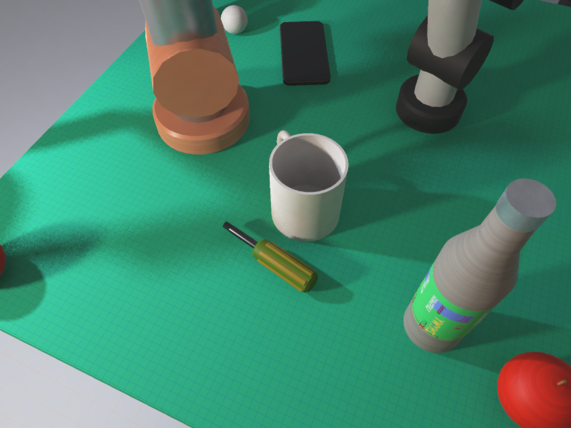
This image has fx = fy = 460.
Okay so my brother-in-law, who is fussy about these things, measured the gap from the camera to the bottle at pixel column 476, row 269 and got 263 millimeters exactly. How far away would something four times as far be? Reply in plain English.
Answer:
That comes to 1052 millimeters.
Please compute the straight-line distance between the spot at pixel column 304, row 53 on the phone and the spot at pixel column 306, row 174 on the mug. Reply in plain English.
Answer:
I get 196 millimeters.
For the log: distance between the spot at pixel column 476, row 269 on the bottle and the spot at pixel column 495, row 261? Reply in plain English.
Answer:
It comes to 12 millimeters.
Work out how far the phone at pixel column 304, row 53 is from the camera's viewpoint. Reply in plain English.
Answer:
The depth is 555 millimeters.
